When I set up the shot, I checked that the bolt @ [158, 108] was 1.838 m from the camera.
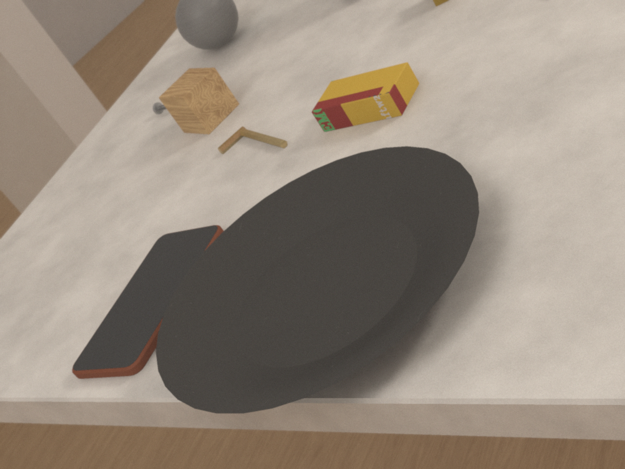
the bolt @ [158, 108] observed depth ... 1.838 m
